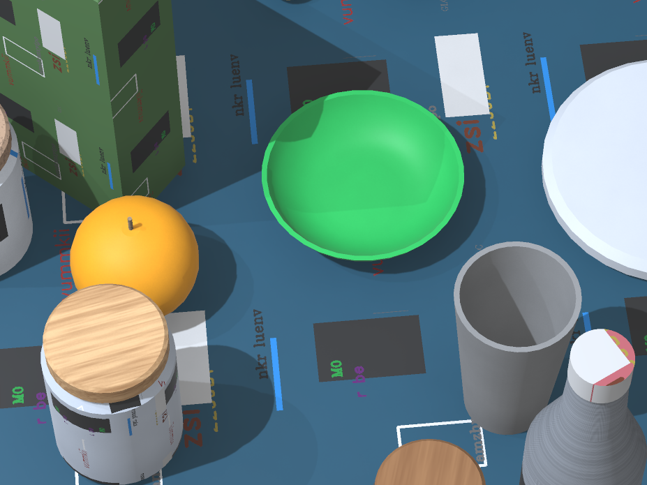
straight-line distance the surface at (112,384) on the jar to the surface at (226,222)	20cm.
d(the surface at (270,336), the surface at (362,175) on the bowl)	12cm.
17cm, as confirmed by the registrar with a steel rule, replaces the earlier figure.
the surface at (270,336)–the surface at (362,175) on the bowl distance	17cm.
